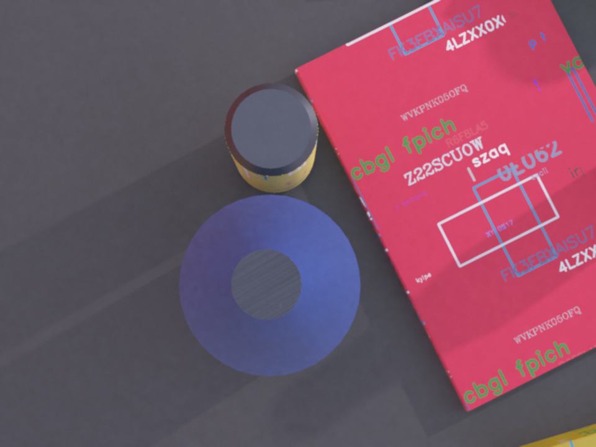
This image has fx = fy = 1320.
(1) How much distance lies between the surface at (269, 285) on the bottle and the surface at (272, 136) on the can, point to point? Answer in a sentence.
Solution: The segment joining the surface at (269, 285) on the bottle and the surface at (272, 136) on the can has a length of 19.6 cm.
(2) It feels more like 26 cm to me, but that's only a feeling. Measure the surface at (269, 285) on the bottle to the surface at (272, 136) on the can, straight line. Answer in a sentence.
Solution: Taking depth into account, the surface at (269, 285) on the bottle and the surface at (272, 136) on the can are 19.6 cm apart.
